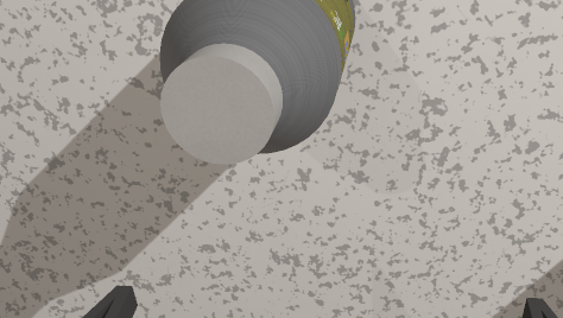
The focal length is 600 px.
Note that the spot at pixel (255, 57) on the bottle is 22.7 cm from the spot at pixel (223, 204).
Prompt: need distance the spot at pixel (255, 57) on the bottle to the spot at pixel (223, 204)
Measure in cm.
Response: 22.7 cm.

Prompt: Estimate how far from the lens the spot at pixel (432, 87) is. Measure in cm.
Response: 37.9 cm.

